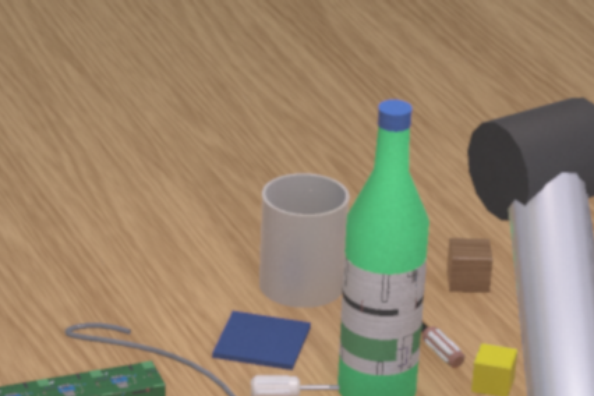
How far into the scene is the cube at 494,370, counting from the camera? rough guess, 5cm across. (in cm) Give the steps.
Actual size ≈ 3.9 cm
Endpoints: (473, 367), (514, 374)
Apparent size = √((514 − 473)² + (374 − 367)²) = 42 px
Focal length ≈ 2470 px
Depth = focal length × actual size / apparent size = 2470 × 3.9 / 42 = 229.4 cm
